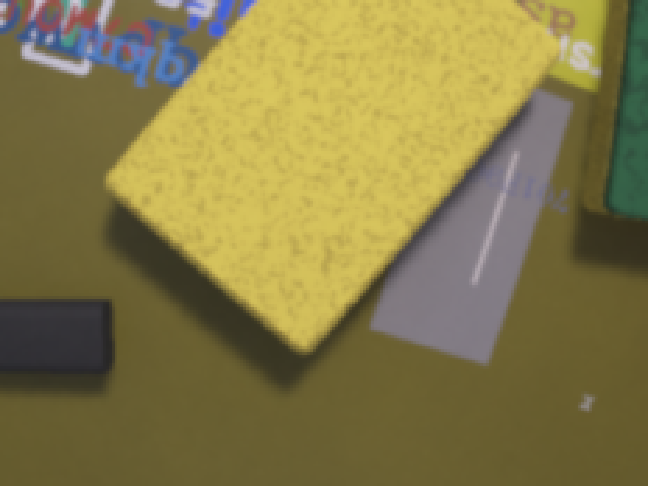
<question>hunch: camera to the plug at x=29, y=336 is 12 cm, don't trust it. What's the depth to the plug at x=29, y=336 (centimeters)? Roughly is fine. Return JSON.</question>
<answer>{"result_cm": 23}</answer>
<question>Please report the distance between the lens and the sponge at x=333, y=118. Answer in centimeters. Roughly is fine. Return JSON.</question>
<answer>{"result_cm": 22}</answer>
